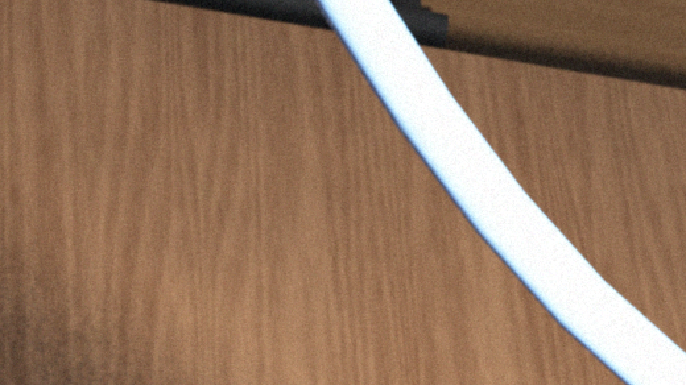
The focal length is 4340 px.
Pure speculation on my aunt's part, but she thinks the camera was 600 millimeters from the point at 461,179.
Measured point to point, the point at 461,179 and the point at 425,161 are 6 millimeters apart.
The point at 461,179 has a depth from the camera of 636 millimeters.
